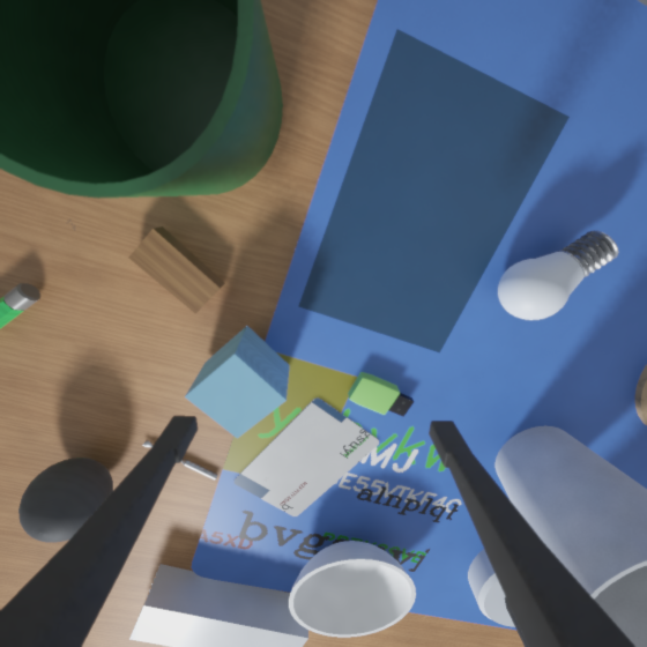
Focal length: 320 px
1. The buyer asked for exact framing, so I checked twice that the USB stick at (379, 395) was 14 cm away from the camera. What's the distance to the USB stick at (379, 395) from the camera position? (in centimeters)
14
